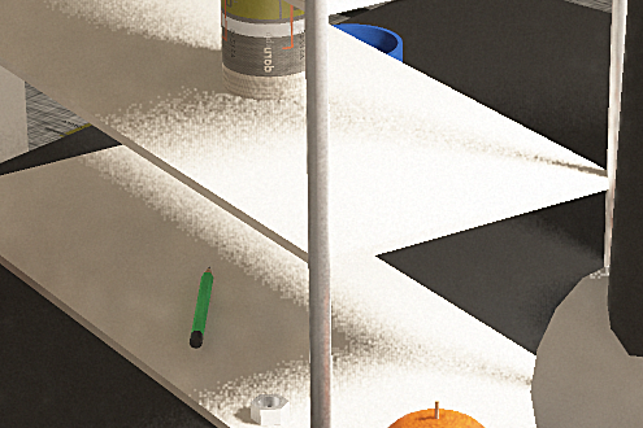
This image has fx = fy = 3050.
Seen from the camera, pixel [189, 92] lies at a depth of 1.81 meters.
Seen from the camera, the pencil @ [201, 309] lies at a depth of 1.85 meters.
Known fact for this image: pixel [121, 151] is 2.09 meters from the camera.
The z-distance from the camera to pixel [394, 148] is 1.73 meters.
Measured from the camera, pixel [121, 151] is 2.09 meters away.
